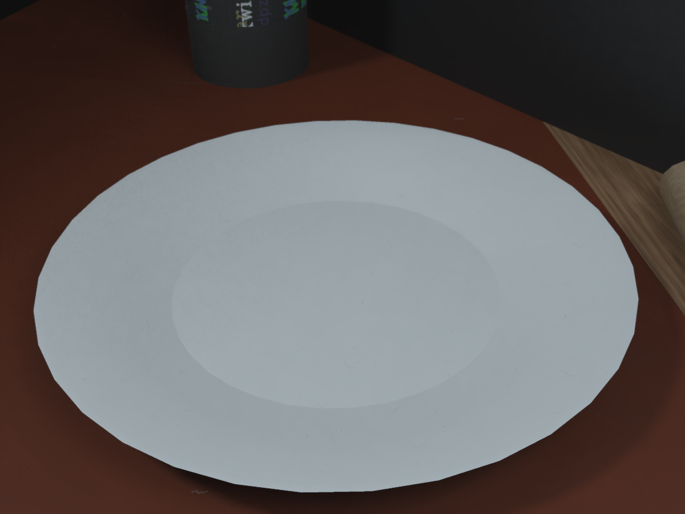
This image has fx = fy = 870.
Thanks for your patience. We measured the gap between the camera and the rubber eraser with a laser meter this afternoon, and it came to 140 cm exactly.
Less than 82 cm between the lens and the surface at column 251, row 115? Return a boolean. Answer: true
